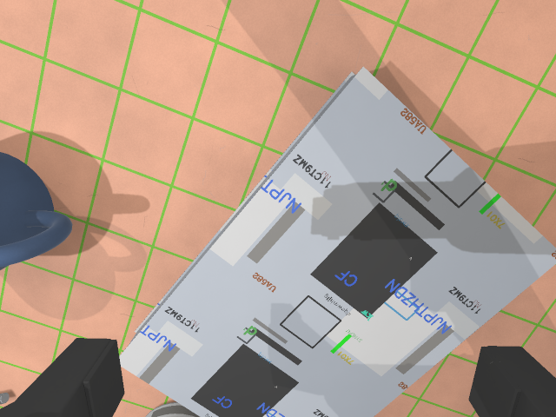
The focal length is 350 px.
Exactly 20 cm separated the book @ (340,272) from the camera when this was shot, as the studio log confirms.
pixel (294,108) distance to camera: 20 cm.
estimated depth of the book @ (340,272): 20 cm.
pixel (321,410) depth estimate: 23 cm.
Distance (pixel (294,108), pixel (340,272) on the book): 10 cm.
